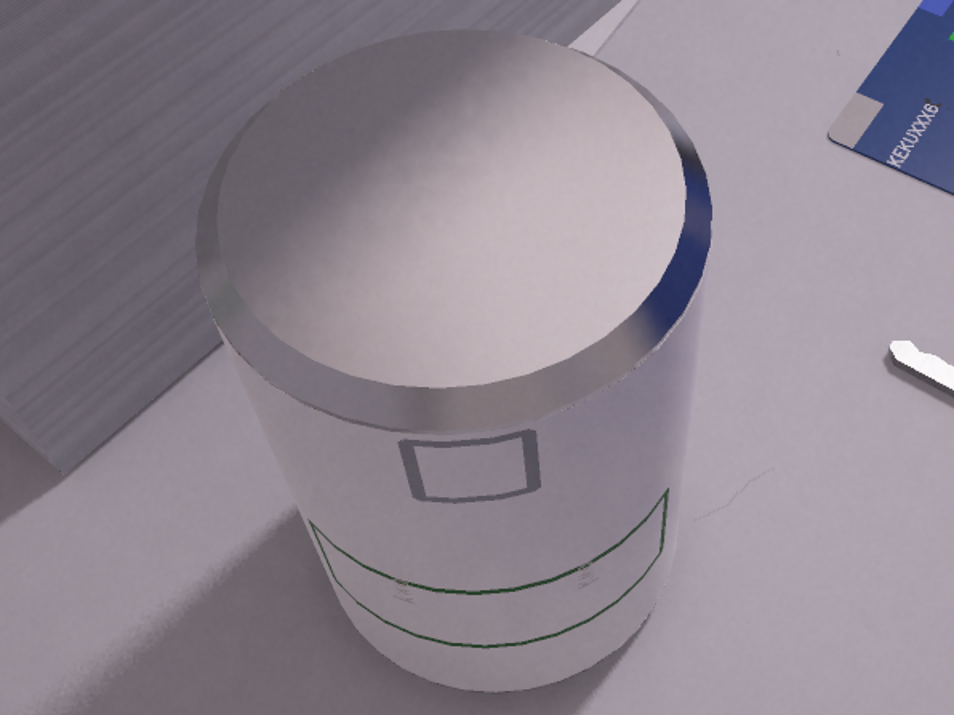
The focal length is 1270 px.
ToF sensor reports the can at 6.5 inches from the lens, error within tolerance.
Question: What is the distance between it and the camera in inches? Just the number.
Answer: 6.5

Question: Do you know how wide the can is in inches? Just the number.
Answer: 2.8

